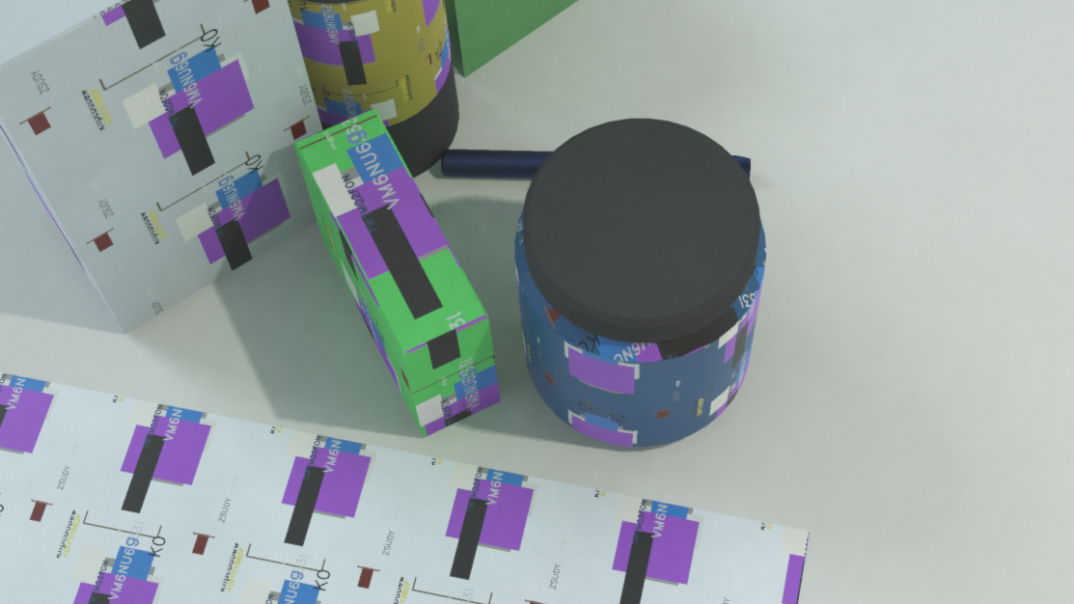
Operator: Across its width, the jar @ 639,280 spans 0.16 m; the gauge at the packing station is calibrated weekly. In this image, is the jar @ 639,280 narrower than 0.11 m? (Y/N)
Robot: N
